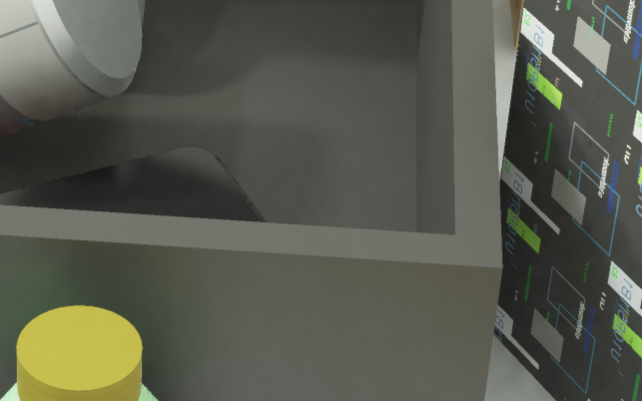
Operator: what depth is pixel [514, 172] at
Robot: Approx. 77.5cm.
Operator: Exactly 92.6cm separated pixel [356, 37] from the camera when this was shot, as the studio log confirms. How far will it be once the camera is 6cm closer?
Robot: 86.6cm.
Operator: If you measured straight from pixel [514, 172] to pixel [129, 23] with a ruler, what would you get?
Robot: Approx. 12.5cm.
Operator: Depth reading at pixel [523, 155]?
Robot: Approx. 76.7cm.
